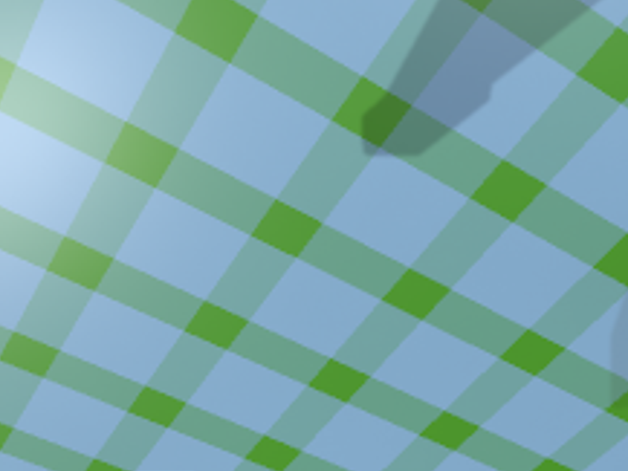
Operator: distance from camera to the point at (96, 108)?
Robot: 11.8 cm
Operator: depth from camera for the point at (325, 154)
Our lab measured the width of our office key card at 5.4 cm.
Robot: 11.9 cm
